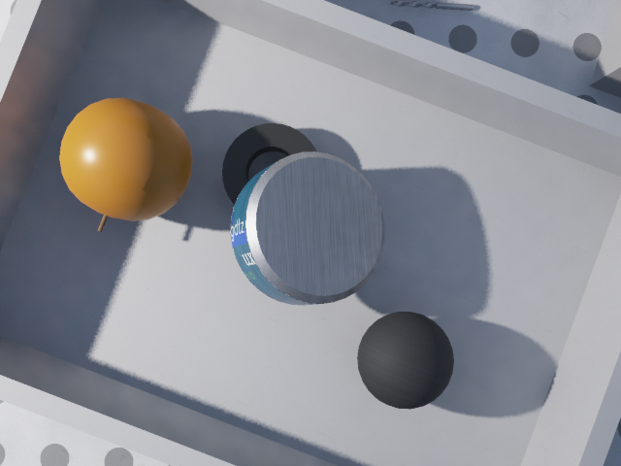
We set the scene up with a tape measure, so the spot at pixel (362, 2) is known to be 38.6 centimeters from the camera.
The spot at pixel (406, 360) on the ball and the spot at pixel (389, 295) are 5.6 centimeters apart.
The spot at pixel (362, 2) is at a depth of 38.6 centimeters.
